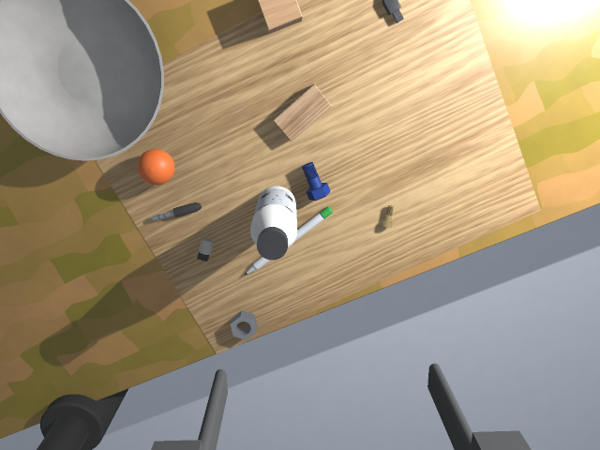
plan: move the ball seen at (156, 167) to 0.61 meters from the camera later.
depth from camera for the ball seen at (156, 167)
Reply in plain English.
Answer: Depth: 0.524 meters.
